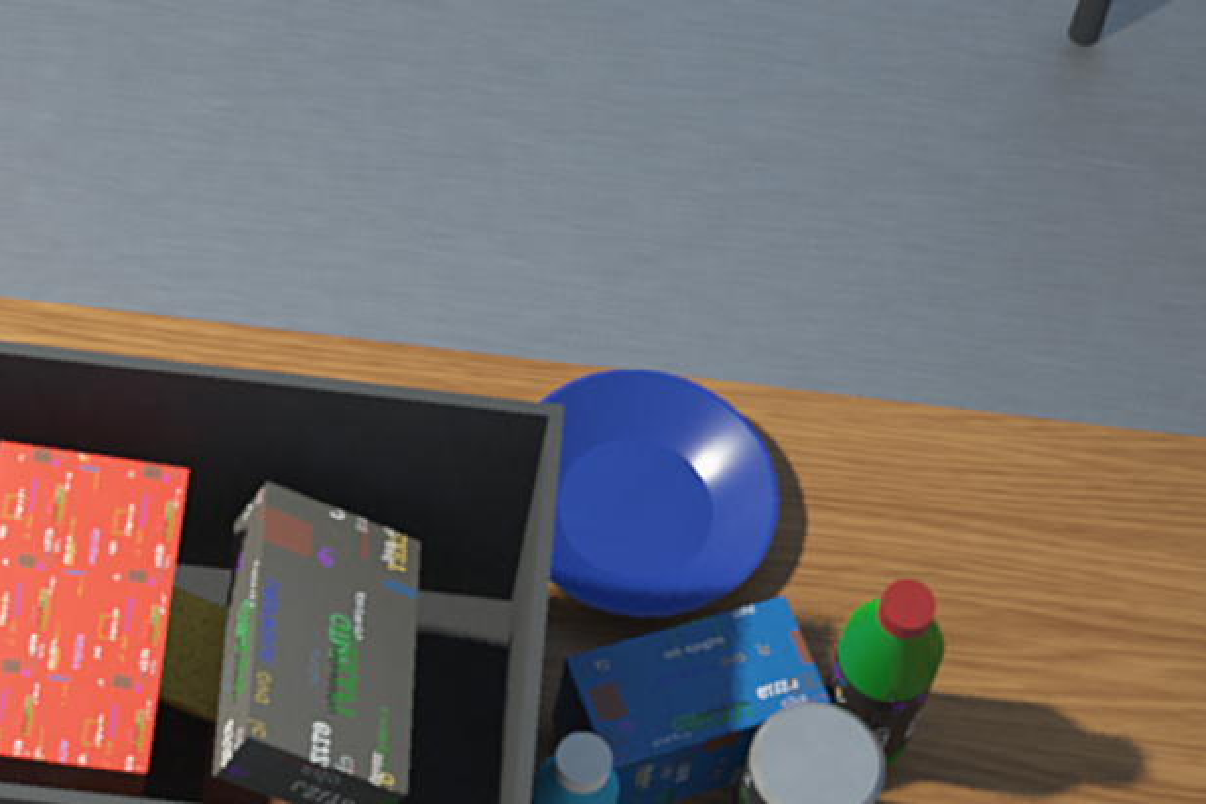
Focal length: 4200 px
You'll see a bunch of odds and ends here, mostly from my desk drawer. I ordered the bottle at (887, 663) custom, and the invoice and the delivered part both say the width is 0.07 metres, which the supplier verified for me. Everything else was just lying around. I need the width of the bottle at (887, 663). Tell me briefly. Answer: 0.07 metres
